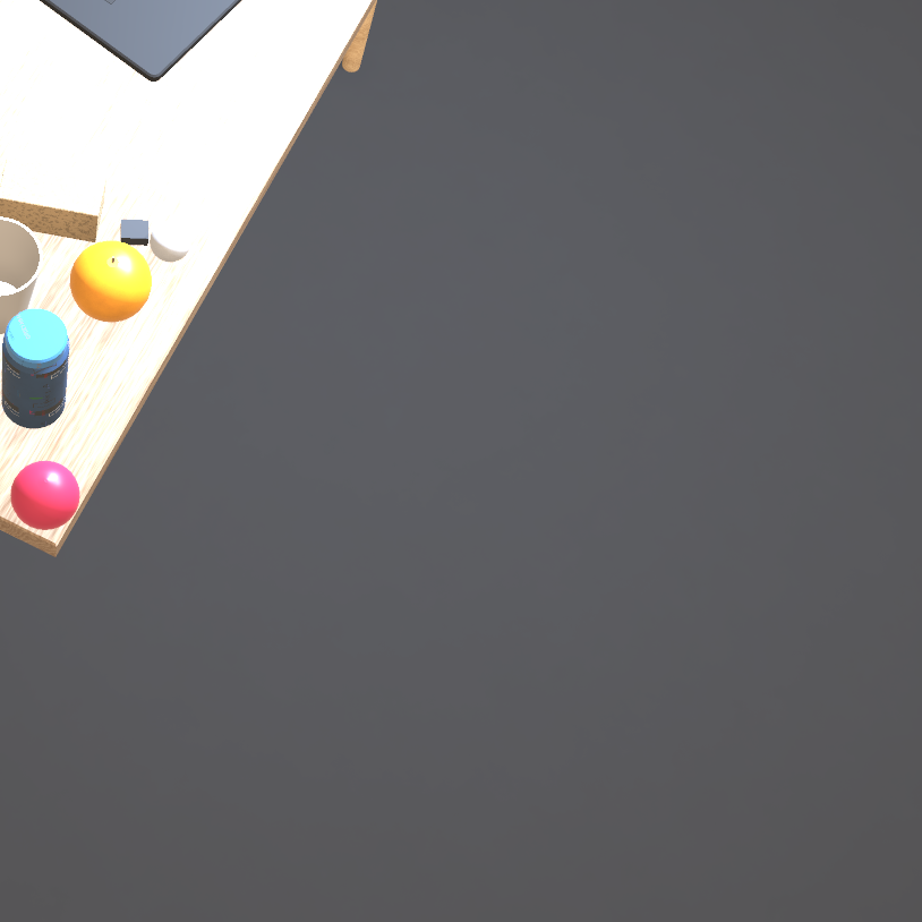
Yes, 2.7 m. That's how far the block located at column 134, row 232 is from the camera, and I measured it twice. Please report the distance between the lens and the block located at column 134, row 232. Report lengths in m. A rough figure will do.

2.7 m.

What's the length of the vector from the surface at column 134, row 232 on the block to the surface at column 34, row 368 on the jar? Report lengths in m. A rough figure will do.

~0.3 m.

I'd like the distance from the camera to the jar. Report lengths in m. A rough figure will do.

~2.5 m.

